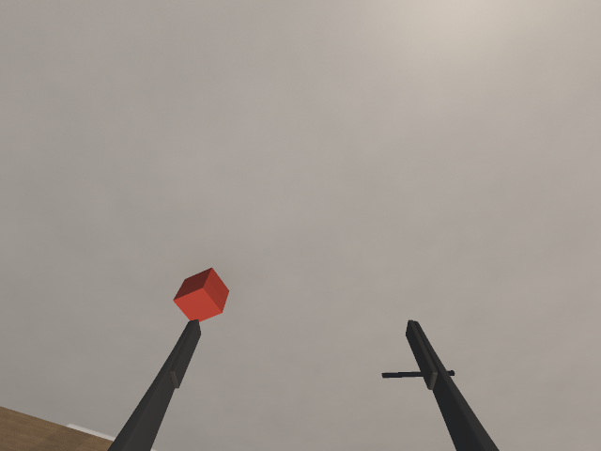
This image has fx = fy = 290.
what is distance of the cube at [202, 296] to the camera 20.6 cm
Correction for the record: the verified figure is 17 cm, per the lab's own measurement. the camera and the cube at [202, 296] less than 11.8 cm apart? Nope
